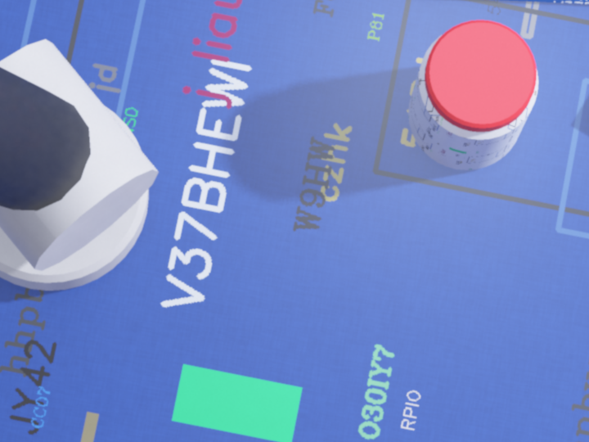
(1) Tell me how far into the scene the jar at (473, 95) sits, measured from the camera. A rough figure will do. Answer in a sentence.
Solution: I'd say 6 feet.
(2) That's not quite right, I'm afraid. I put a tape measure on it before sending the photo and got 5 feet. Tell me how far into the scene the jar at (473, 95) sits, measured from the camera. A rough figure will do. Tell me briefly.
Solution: 5 feet from the camera.
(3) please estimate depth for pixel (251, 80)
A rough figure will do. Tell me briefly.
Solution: 5 feet.
